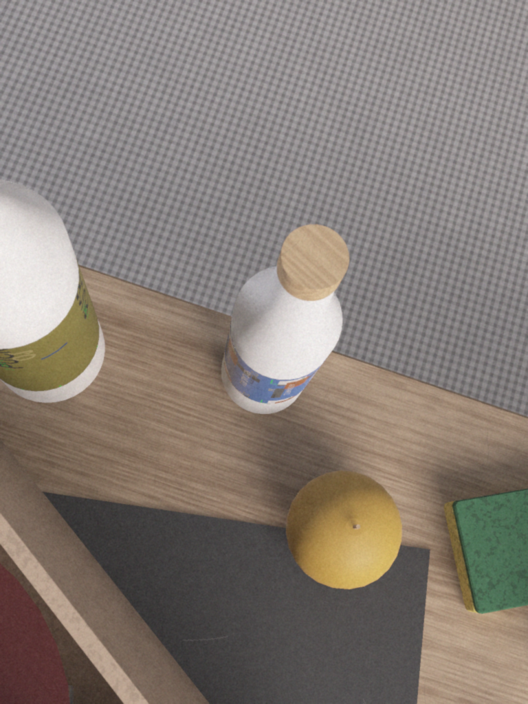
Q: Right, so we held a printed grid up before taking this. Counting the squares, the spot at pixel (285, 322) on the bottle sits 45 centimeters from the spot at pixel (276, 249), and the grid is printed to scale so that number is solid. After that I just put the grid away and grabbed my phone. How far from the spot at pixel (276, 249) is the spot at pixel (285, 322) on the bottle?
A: 45 centimeters
